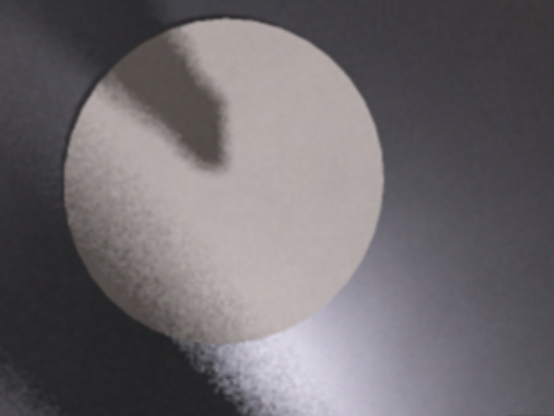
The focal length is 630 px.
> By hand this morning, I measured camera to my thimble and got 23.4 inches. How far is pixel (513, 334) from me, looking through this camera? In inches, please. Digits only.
8.9
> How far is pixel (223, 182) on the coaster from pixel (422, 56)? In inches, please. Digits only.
2.9
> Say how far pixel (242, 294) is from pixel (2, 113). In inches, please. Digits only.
3.5
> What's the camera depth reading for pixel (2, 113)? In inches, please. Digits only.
6.6
